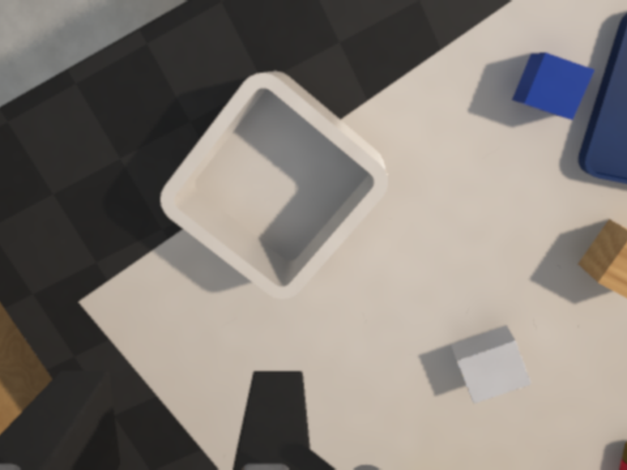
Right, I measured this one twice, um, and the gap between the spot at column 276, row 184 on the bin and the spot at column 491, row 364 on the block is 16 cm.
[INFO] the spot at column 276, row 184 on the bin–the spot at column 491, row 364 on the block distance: 16 cm
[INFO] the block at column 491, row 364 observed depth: 35 cm
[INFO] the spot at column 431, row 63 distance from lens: 33 cm
